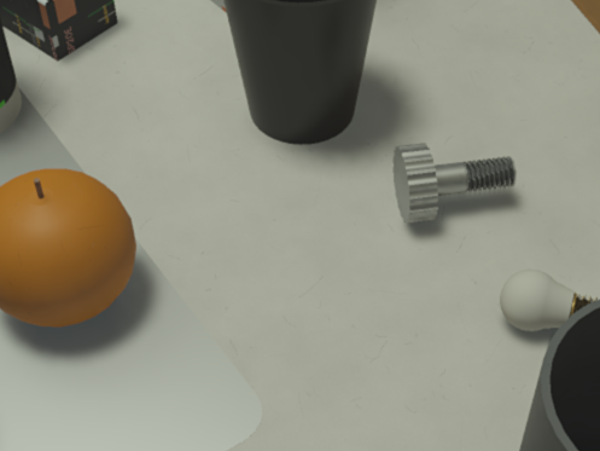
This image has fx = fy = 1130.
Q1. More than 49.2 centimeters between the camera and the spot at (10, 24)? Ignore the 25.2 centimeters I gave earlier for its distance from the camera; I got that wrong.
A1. yes

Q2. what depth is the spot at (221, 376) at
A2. 50.5 centimeters or so.

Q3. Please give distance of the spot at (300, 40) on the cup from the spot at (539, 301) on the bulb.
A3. Around 16.7 centimeters, point to point.

